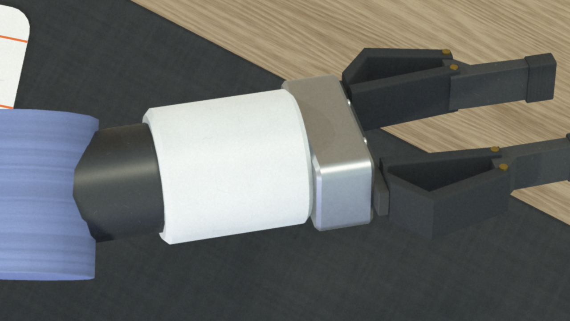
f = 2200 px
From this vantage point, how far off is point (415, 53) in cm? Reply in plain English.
123 centimetres.
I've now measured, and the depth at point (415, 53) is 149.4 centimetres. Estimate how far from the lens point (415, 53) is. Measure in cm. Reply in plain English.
The camera is 149.4 centimetres from point (415, 53).
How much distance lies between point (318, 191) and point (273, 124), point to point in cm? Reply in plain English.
5.1 centimetres
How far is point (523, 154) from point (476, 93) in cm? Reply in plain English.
It comes to 9.1 centimetres.
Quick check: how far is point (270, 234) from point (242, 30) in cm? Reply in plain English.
Straight line: 103.4 centimetres.
